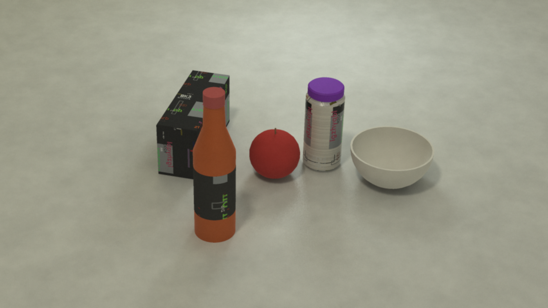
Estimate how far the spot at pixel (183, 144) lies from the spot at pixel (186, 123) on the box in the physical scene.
about 3 centimetres
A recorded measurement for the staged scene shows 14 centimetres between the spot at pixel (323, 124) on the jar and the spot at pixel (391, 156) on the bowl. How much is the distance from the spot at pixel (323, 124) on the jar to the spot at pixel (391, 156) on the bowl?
14 centimetres
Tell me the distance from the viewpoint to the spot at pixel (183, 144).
about 151 centimetres
